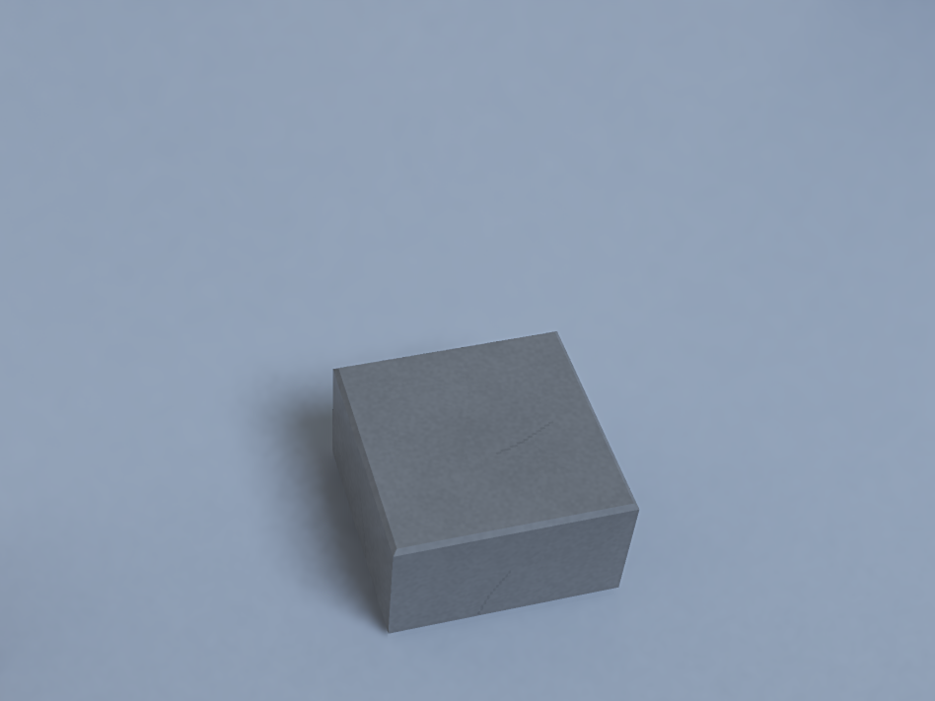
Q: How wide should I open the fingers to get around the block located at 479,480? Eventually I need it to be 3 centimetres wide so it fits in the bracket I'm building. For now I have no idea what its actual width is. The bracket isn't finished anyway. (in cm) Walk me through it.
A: Distance ≈ 20.6 cm
Endpoints: (349, 503), (611, 450)
Span in pixels = √((611 − 349)² + (503 − 450)²) = 267 px
Focal length ≈ 1490 px
True span = distance × span in pixels ÷ focal length = 20.6 × 267 ÷ 1490 = 3.7 cm
